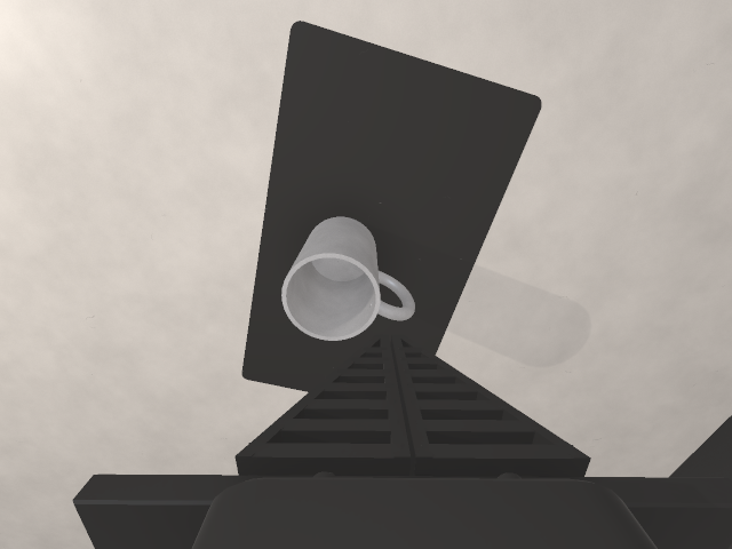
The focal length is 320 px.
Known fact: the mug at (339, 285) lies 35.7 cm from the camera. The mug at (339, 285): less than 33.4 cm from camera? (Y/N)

N

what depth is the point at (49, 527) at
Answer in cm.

55.9

